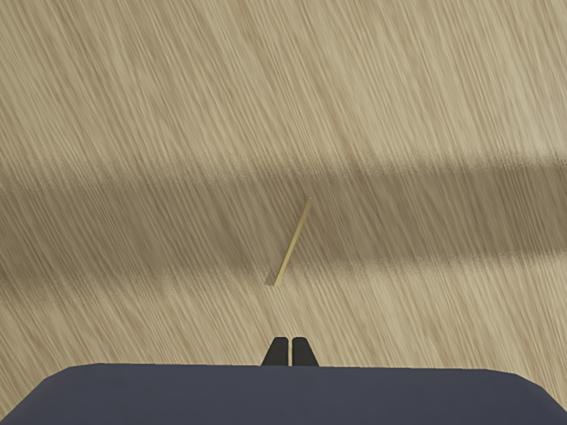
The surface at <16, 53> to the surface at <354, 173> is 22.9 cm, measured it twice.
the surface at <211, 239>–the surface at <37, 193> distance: 12.1 cm
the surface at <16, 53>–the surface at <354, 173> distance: 22.9 cm
